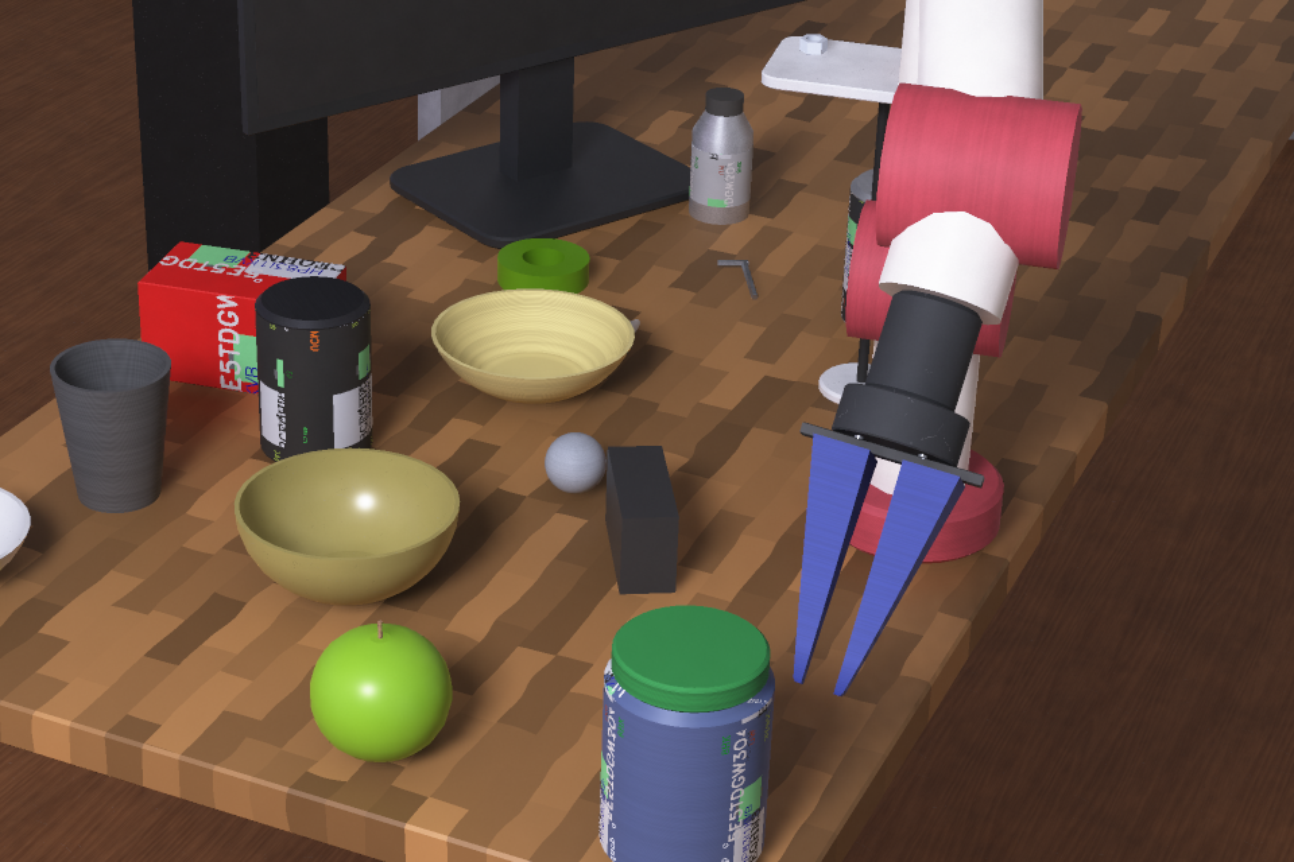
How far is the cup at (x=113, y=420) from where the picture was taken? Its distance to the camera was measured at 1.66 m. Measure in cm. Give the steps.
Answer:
Depth = 166.0 cm, as given
Answer: 166.0 cm
